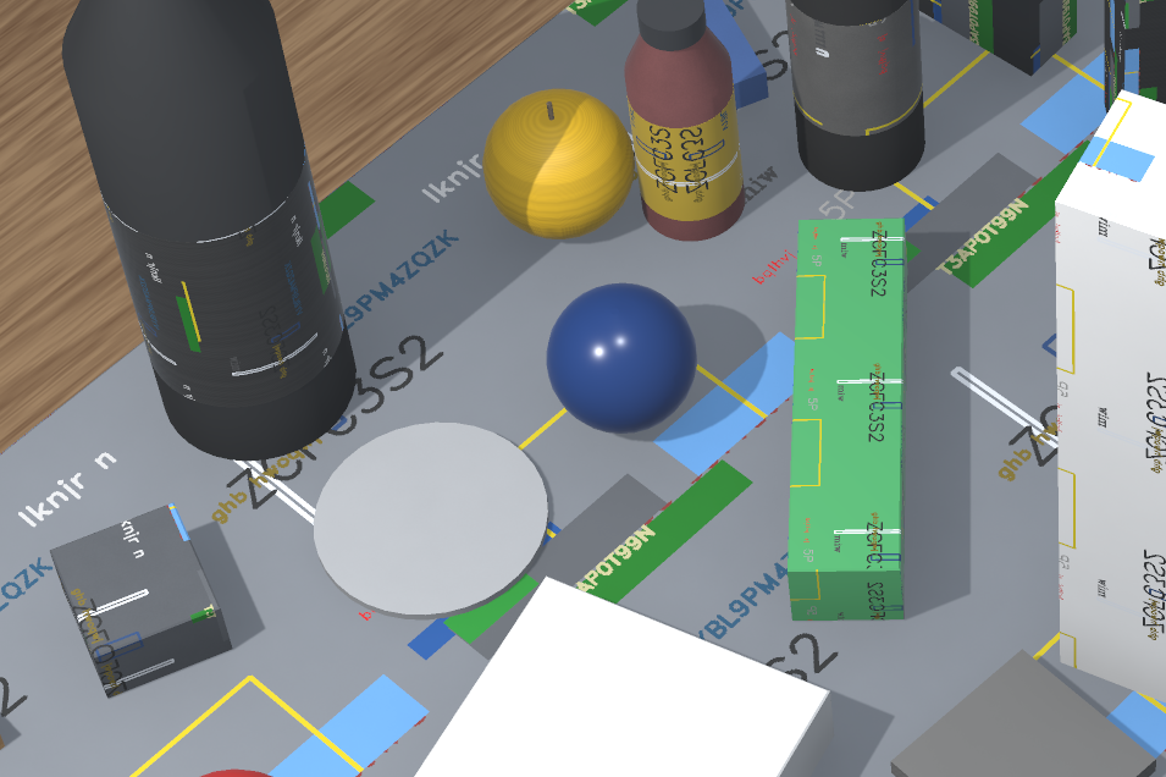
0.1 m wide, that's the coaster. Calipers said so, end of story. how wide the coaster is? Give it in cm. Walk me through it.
True span = 10.0 cm (from the question)
No estimate is needed, so the answer is 10.0 cm.
